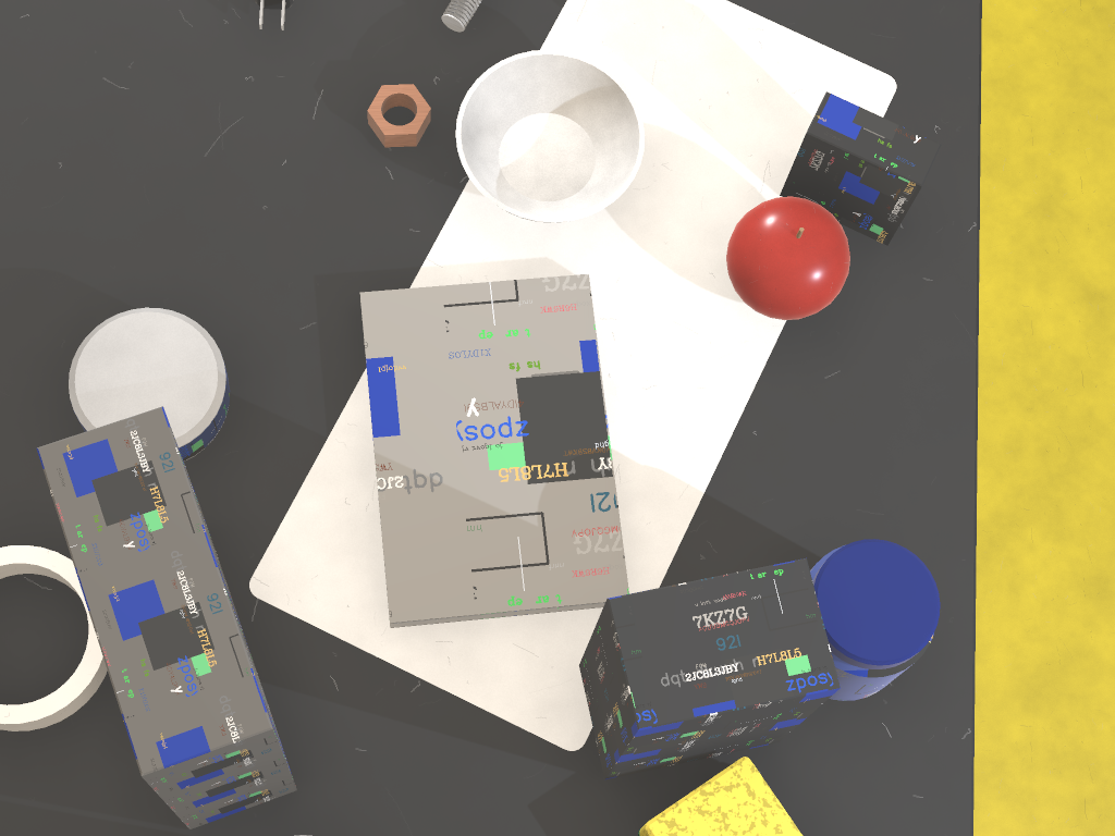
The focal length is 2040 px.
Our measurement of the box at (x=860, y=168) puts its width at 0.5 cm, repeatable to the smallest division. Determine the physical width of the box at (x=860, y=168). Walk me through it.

0.5 cm can't be right, so I'll go by the picture.
Depth ≈ 113.7 cm
Edges: (801, 142), (916, 195)
Size in the image = sqrt((916 - 801)^2 + (195 - 142)^2) = 127 px
Physical size = depth * size in the image / focal length = 113.7 * 127 / 2040 = 7.1 cm
